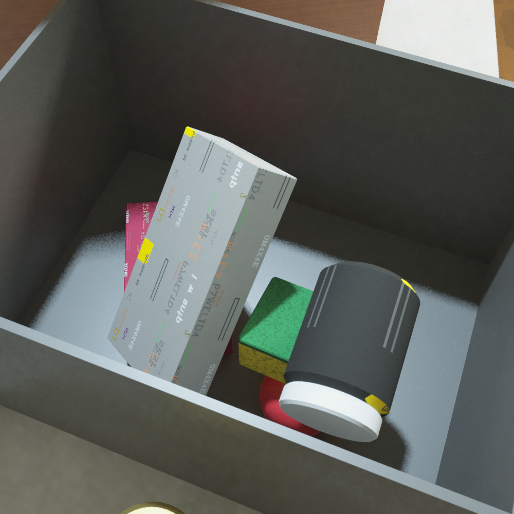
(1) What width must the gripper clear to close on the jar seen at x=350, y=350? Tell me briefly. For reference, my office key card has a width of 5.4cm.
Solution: 7cm
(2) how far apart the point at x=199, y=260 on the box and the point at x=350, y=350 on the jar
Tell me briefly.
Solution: Just about 12.5cm.
